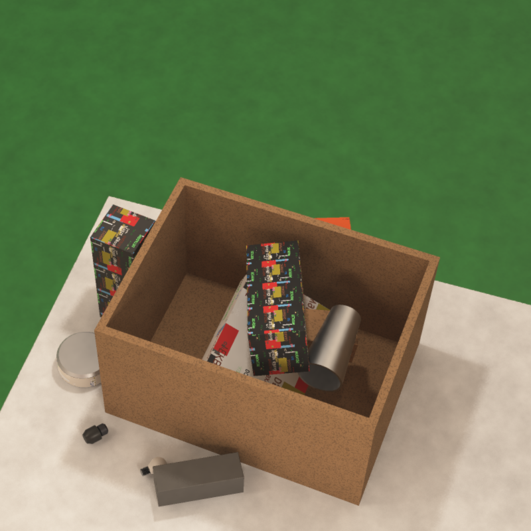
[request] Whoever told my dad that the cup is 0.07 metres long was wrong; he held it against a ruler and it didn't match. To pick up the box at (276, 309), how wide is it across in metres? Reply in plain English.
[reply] It's about 0.08 metres across.
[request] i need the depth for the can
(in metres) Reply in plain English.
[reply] Maybe 1.87 metres.
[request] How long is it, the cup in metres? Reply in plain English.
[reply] About 0.13 metres.
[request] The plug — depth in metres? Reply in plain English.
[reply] Maybe 1.81 metres.
